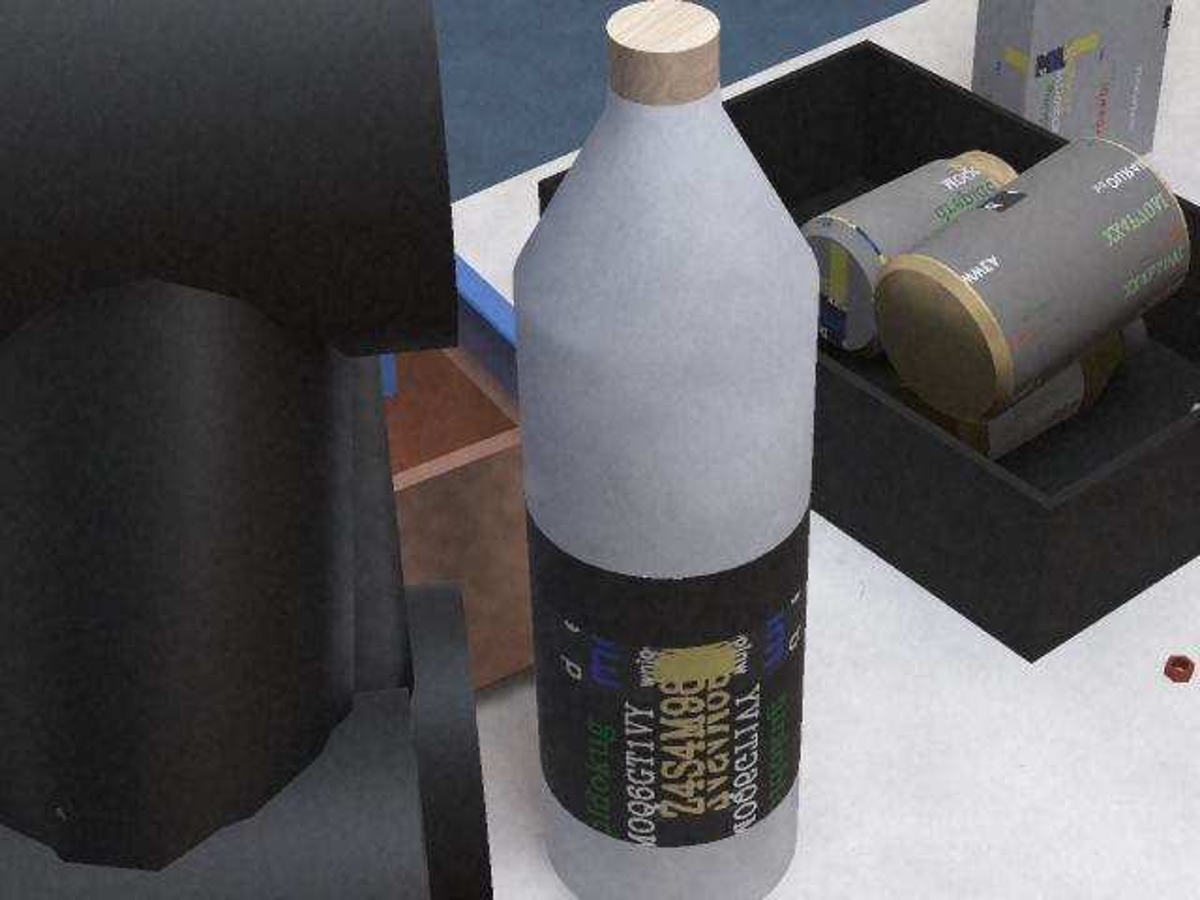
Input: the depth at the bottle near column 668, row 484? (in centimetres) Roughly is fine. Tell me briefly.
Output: The camera is 64 centimetres from the bottle near column 668, row 484.
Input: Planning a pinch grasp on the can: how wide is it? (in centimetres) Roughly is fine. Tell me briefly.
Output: I'd put it at 7 centimetres.
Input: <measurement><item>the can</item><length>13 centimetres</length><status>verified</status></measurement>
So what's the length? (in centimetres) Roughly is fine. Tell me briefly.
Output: 13 centimetres end to end.
